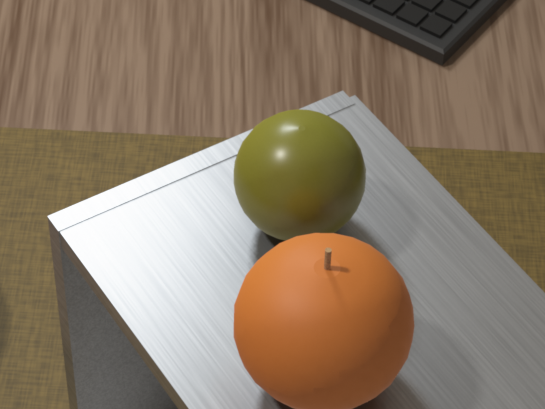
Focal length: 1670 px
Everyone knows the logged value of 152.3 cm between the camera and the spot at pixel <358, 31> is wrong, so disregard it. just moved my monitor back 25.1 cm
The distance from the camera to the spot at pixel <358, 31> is 114 cm.
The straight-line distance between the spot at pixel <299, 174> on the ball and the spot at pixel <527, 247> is 35.4 cm.
